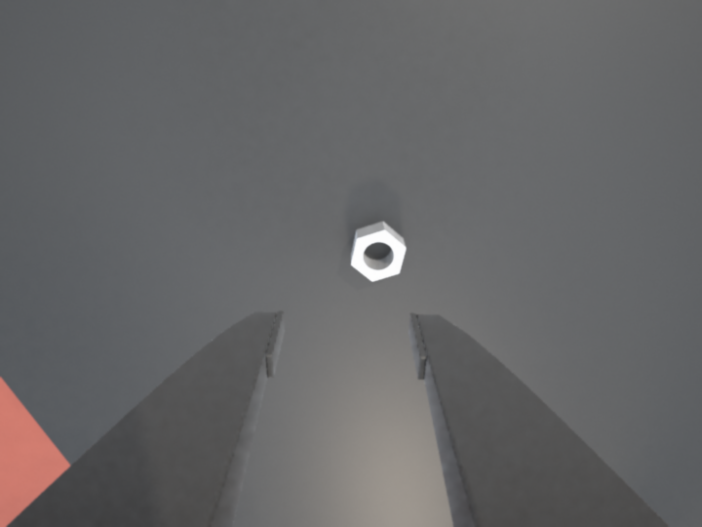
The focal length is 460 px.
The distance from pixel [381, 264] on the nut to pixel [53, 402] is 23.2 cm.
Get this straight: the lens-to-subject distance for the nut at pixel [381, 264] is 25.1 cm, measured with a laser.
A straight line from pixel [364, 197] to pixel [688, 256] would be 18.5 cm long.
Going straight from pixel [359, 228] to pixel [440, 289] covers 6 cm.
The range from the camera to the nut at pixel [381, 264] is 25.1 cm.
